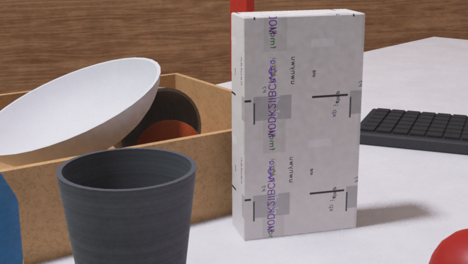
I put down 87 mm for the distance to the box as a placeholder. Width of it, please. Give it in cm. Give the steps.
Distance ≈ 56.7 cm
Endpoints: (232, 125), (360, 124)
Span in pixels = √((360 − 232)² + (125 − 124)²) = 128 px
Focal length ≈ 710 px
Physical span = distance × span in pixels / focal length = 56.7 × 128 / 710 = 10.2 cm
